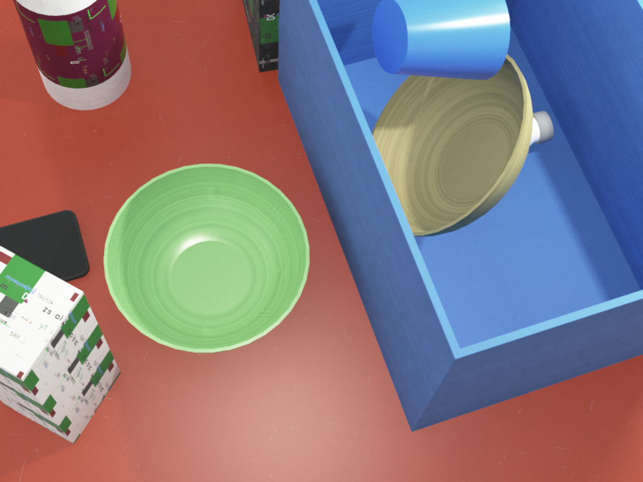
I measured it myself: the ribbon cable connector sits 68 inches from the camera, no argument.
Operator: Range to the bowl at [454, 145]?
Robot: About 35.5 inches
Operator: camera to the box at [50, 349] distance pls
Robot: About 27.5 inches
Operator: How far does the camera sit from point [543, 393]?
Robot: About 35.6 inches
